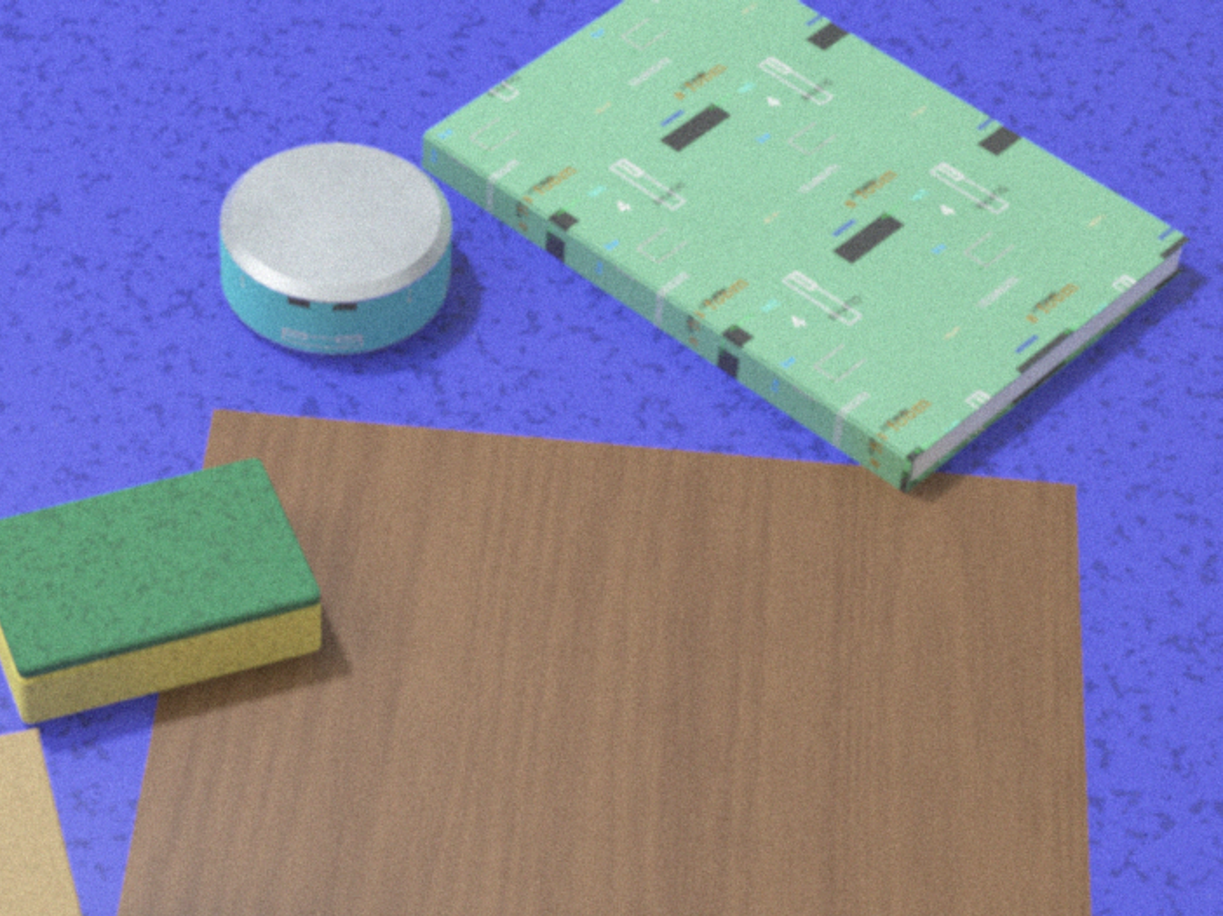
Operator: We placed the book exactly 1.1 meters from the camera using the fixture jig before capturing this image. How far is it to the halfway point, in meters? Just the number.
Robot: 0.55
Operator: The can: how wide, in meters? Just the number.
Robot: 0.07
